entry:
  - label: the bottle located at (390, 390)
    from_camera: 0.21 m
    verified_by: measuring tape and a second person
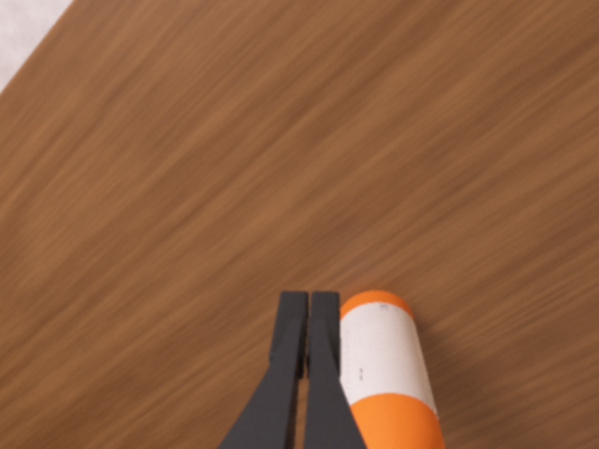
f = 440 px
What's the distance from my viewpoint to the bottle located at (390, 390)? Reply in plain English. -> Using the given value, 0.21 m.
